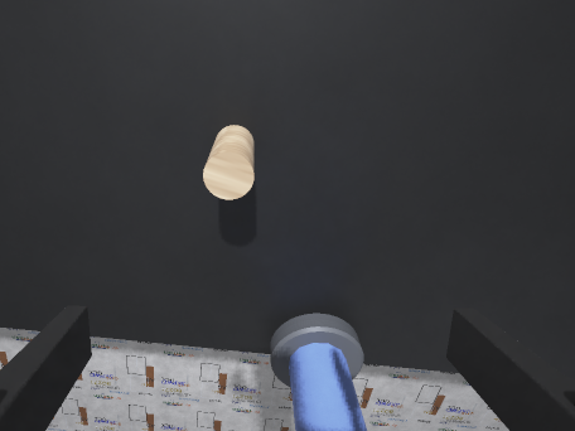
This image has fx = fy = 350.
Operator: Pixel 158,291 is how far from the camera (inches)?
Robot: 12.7
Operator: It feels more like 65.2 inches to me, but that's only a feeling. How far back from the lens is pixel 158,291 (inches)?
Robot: 12.7
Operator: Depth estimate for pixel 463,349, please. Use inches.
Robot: 4.2
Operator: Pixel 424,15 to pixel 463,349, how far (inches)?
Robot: 8.5
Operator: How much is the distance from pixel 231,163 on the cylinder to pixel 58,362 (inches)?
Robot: 5.5
